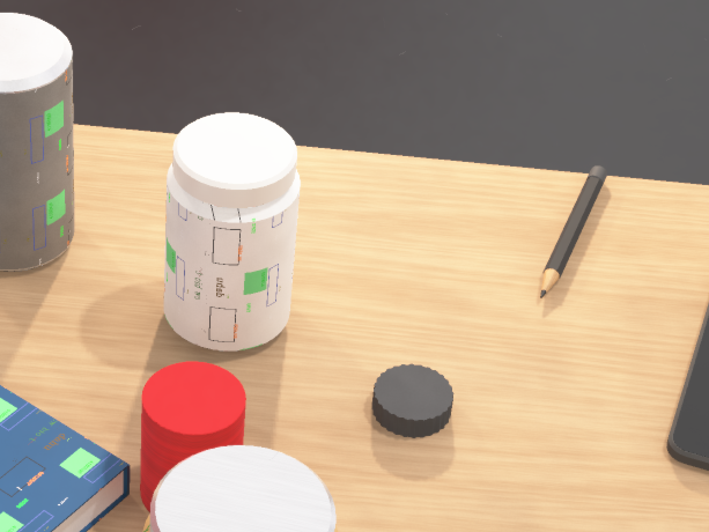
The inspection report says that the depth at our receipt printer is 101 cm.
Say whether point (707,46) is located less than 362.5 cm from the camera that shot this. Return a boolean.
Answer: true
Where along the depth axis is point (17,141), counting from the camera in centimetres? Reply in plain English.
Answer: About 97.8 cm from the camera.
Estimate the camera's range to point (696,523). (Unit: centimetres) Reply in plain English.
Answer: It's roughly 94.3 cm from the lens.
